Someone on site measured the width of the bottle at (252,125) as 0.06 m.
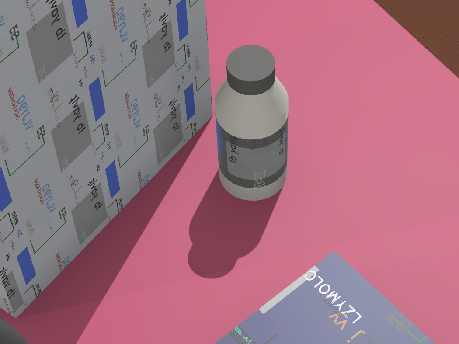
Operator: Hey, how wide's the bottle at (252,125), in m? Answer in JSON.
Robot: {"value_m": 0.06}
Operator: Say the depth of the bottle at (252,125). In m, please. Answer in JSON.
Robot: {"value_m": 0.915}
